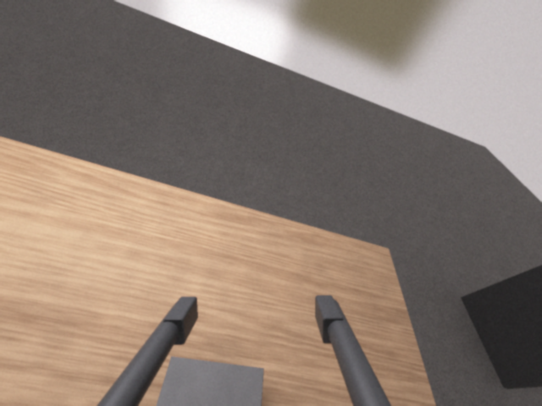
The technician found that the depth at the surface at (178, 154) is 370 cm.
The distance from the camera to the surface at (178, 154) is 370 cm.
